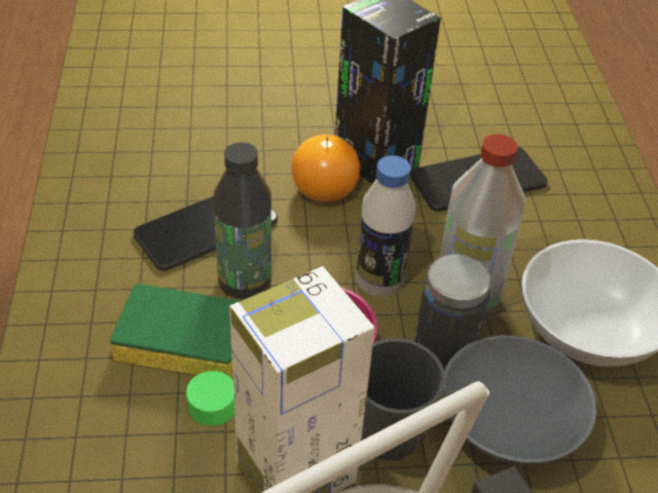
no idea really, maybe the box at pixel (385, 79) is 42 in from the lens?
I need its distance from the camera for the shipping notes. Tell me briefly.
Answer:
Depth: 37.7 in.
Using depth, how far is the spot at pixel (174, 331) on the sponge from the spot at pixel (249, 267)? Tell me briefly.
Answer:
It comes to 3.8 in.
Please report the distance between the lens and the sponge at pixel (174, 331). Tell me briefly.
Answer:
33.8 in, roughly.
